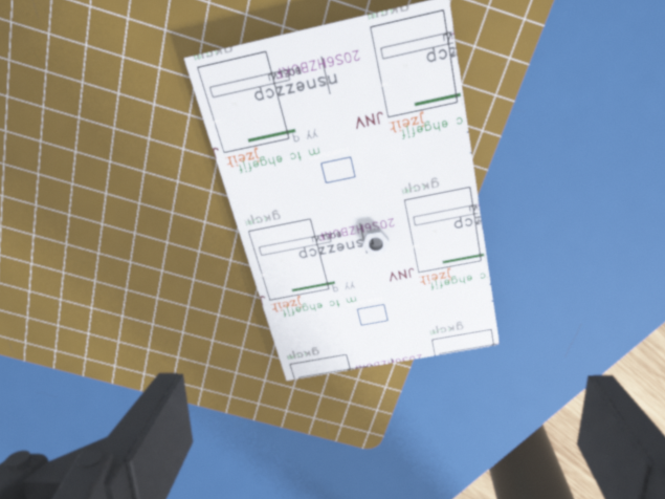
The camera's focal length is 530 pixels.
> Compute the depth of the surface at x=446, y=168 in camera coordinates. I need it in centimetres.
27.9 cm
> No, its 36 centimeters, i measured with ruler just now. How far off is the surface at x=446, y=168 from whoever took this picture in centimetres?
36 cm
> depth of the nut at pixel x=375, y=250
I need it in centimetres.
37.9 cm
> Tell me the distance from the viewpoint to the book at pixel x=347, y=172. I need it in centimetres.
36.7 cm
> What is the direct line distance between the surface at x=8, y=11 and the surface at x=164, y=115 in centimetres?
11.5 cm
